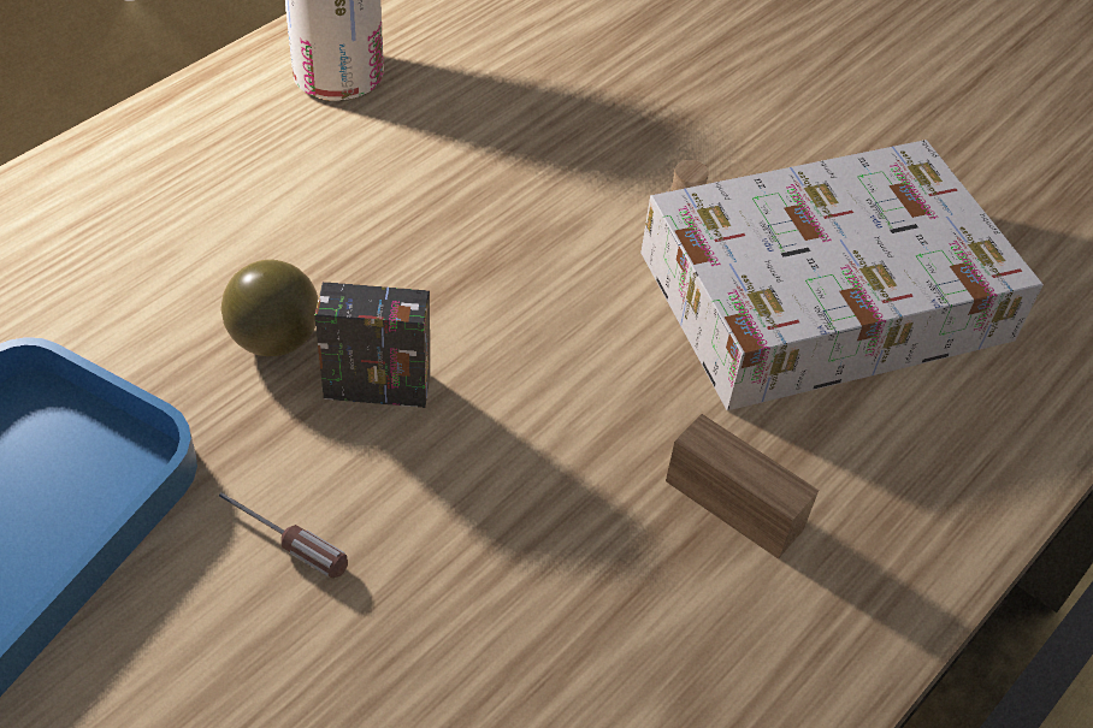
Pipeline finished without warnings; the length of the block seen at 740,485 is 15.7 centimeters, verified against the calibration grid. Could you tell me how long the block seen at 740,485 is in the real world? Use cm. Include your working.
Physical size ~ 15.7 cm, as given
There's nothing to calculate: the length is 15.7 cm.
